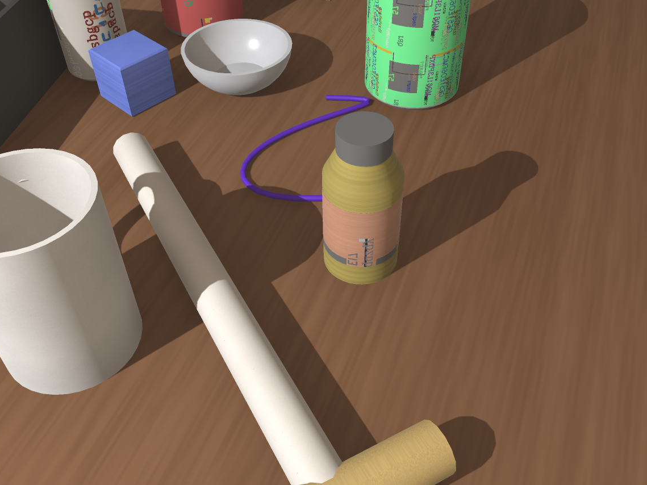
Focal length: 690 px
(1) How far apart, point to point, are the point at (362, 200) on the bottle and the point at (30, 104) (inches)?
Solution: 12.4 inches.
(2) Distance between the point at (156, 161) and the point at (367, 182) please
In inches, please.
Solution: 6.6 inches.
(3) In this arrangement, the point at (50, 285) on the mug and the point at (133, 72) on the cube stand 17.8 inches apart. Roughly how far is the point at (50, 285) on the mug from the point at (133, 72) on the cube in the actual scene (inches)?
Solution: 17.8 inches.
